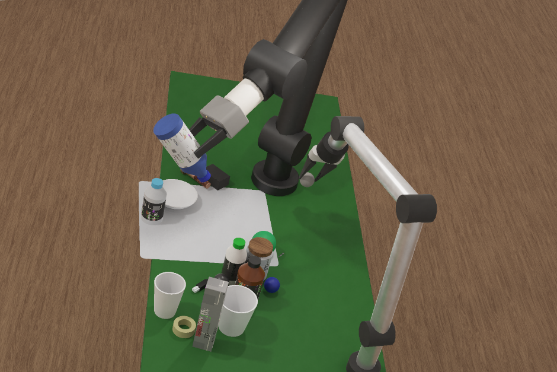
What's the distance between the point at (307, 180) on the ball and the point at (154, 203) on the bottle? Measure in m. Measured in 3D, the distance from the point at (307, 180) on the ball to the point at (154, 203) on the bottle is 0.41 m.
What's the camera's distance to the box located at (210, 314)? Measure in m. The range from the camera to the box located at (210, 314) is 2 m.
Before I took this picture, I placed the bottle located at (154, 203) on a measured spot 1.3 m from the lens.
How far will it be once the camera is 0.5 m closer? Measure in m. It works out to 0.8 m.
